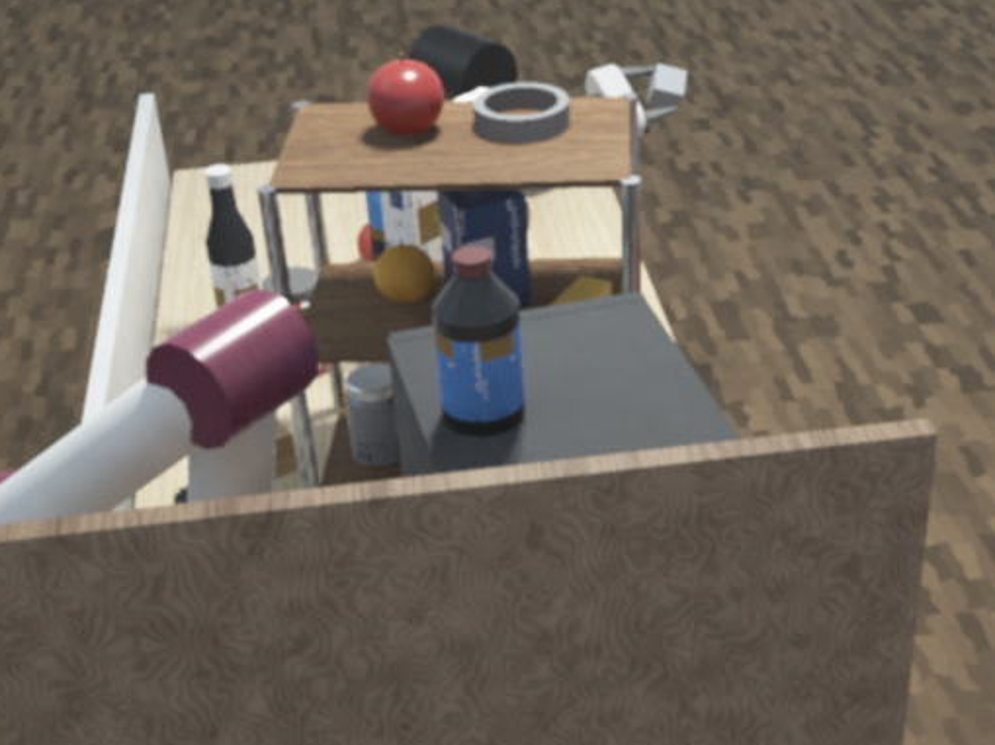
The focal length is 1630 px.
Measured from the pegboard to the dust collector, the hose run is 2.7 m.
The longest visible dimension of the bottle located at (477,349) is 0.15 m.
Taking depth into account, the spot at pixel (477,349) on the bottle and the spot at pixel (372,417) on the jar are 0.51 m apart.
